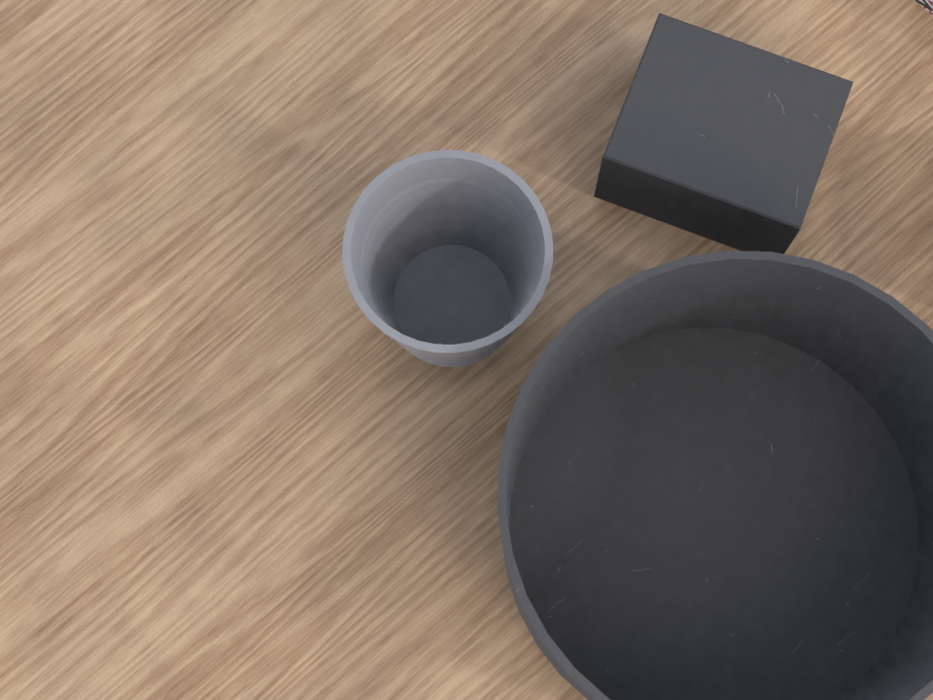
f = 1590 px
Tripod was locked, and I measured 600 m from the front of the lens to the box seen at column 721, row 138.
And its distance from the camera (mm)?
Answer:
About 605 mm, going by the photo. Is 600 m a typo?
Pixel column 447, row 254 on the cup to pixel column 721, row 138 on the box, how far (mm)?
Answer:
119 mm
